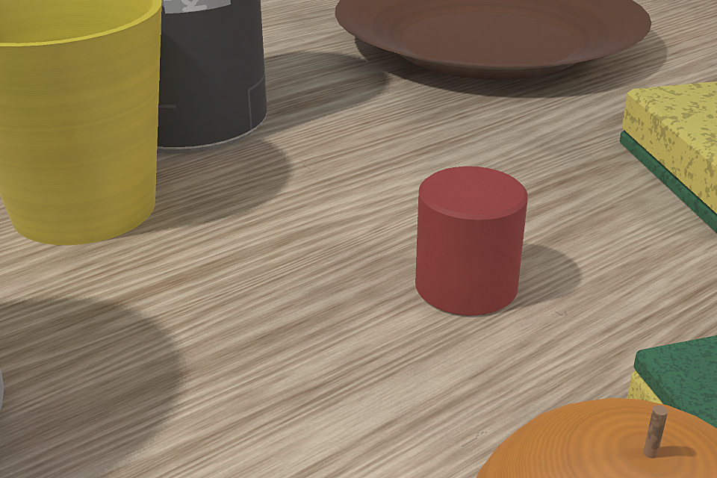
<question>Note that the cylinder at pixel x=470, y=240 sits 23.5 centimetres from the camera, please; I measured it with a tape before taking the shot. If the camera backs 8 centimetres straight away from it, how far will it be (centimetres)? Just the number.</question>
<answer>31.5</answer>
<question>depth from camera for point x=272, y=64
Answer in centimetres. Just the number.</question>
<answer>41.4</answer>
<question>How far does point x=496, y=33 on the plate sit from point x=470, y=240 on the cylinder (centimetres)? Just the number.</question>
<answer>23.1</answer>
